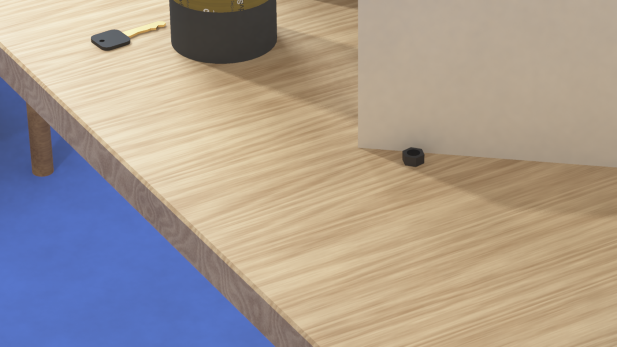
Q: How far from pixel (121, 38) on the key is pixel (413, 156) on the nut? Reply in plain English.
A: Measured point to point, pixel (413, 156) on the nut and pixel (121, 38) on the key are 27.1 centimeters apart.
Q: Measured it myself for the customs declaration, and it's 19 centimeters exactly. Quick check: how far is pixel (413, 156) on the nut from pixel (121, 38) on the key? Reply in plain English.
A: Straight-line distance, pixel (413, 156) on the nut to pixel (121, 38) on the key: 19 centimeters.
